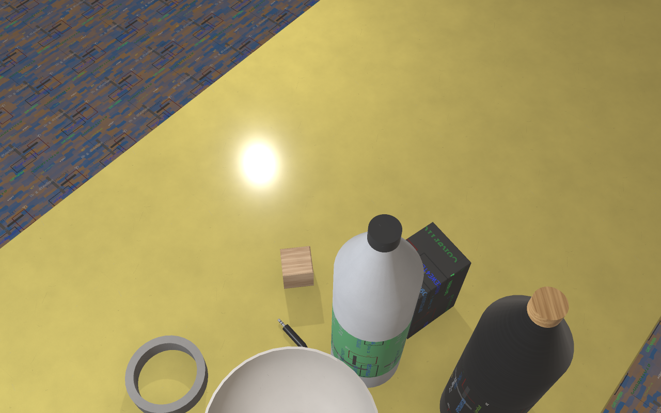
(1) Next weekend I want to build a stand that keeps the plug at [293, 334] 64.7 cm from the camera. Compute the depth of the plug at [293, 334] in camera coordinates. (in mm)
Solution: approx. 845 mm
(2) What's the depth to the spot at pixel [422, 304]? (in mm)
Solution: approx. 774 mm
